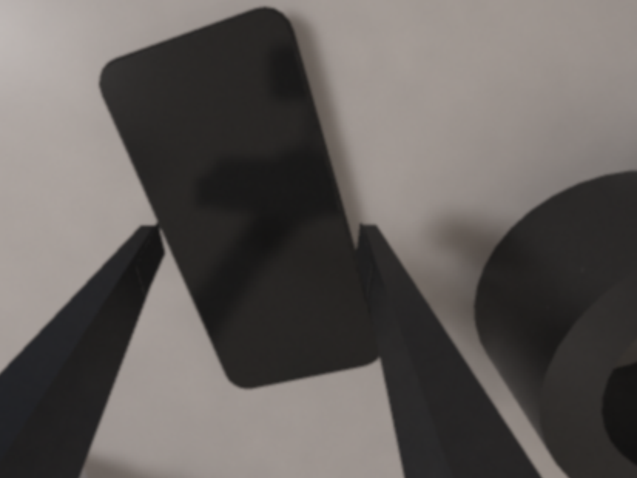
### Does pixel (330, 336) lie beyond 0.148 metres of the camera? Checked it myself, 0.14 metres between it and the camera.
no

